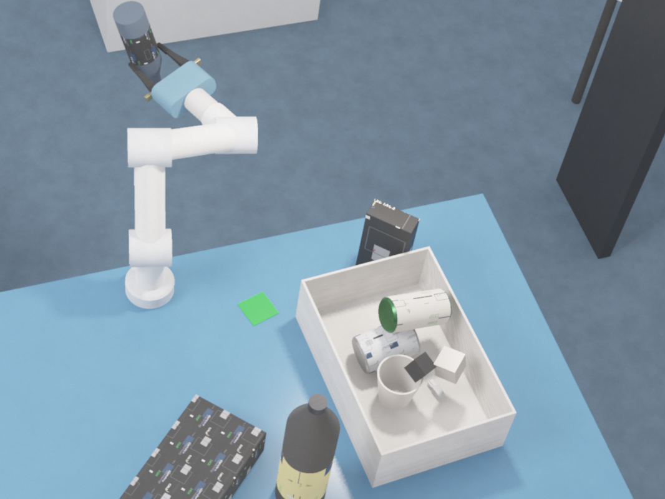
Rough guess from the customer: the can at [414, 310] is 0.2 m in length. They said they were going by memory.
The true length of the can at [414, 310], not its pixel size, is 0.13 m.
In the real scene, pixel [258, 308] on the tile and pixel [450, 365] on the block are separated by 0.4 m, point to point.
